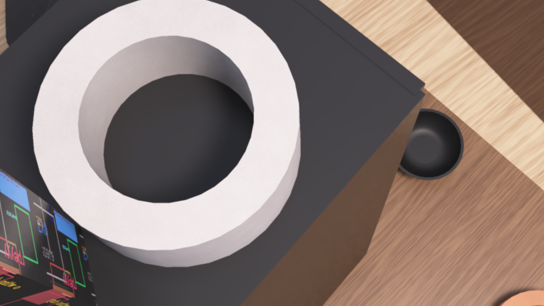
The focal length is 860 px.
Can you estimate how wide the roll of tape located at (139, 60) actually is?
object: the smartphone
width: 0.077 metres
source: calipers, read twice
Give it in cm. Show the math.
Distance ≈ 38.4 cm
Endpoints: (63, 47), (281, 209)
Size in pixels = √((281 − 63)² + (209 − 47)²) = 272 px
Actual size = distance × size in pixels / focal length = 38.4 × 272 / 860 = 12.1 cm
